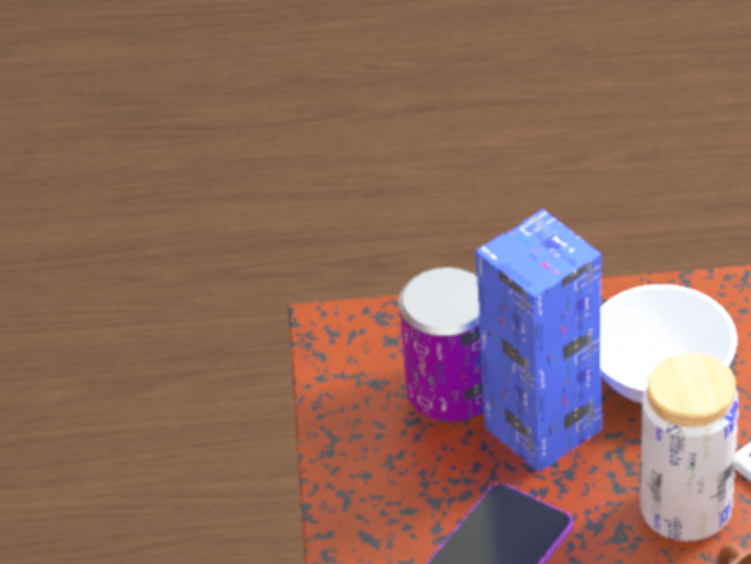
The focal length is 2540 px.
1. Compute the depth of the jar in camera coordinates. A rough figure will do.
1.9 m
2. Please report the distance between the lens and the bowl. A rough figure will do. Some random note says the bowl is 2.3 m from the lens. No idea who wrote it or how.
2.1 m
